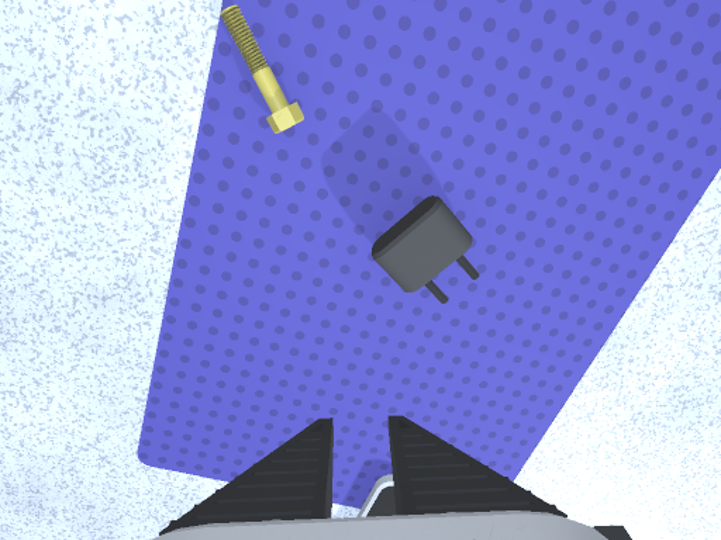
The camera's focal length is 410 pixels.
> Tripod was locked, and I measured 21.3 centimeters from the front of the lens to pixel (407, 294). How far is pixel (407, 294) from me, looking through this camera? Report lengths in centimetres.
21.3 centimeters.
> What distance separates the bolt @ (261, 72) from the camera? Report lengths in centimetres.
Approx. 16.1 centimeters.
